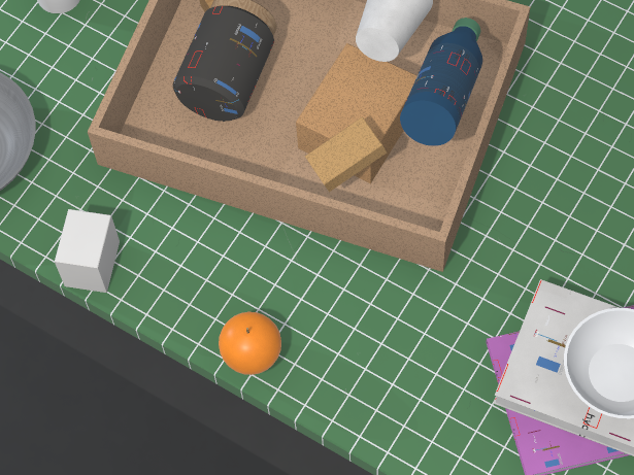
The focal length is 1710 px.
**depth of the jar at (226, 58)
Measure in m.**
1.84

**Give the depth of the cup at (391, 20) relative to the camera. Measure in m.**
1.82

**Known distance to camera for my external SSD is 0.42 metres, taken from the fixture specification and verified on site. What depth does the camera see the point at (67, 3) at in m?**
1.96

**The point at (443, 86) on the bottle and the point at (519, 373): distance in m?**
0.31

